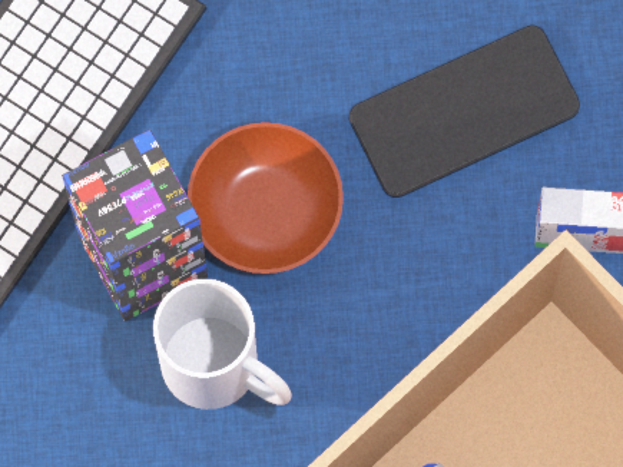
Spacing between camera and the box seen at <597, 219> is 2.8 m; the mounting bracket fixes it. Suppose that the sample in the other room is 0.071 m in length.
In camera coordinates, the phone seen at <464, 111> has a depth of 2.9 m.
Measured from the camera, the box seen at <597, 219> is 2.8 m away.
